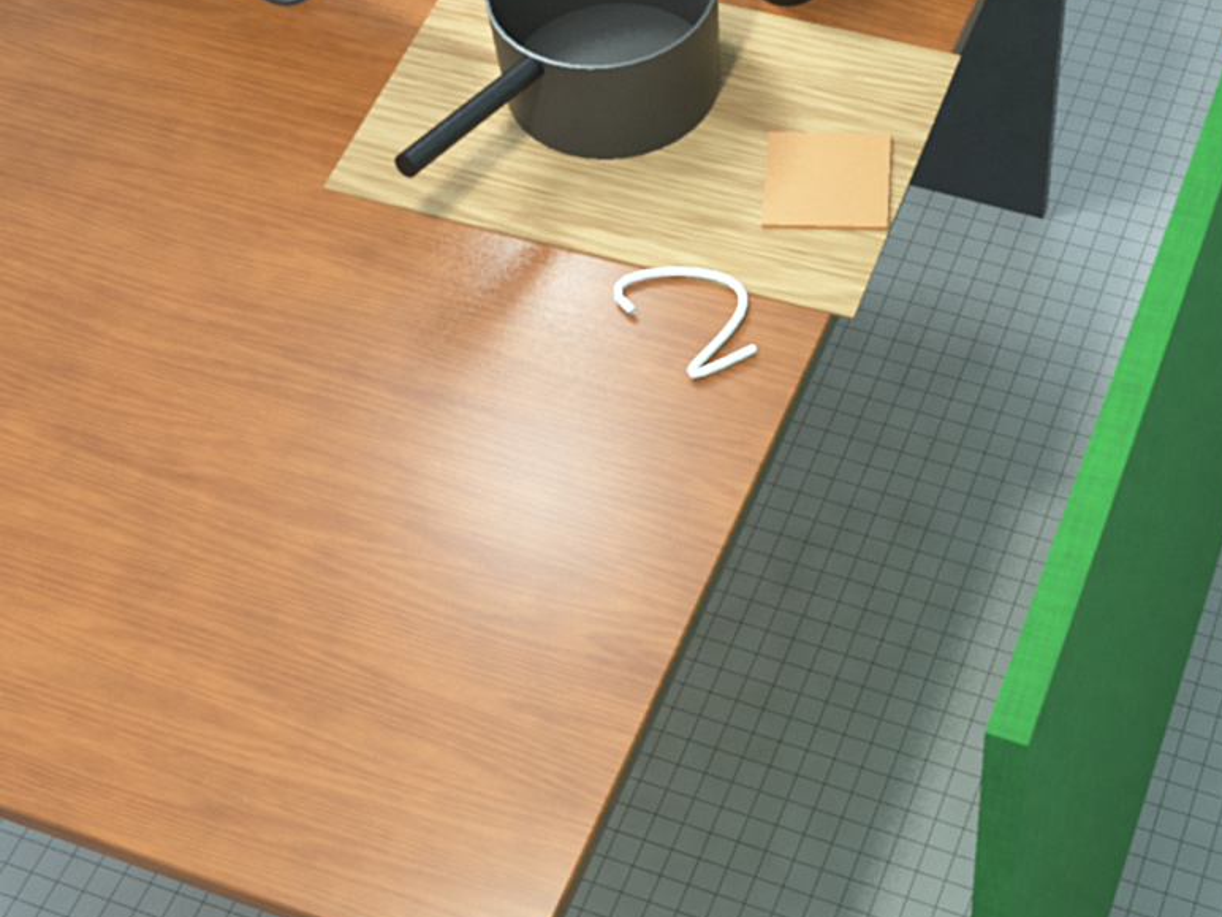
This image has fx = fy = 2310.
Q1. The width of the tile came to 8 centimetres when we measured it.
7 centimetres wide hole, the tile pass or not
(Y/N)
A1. N

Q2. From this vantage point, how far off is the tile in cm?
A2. 149

